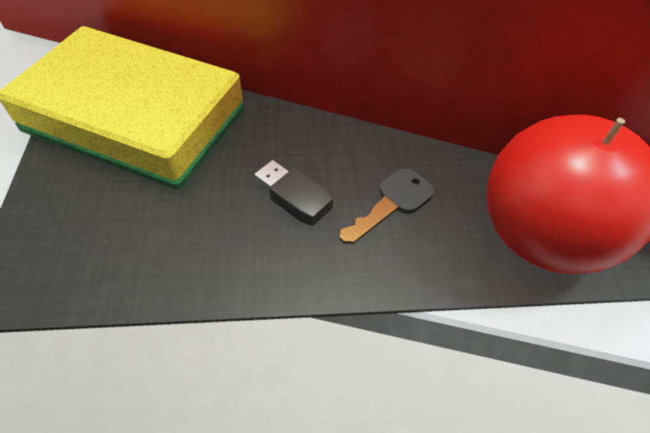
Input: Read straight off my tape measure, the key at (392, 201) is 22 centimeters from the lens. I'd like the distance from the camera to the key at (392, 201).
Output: 22 centimeters.
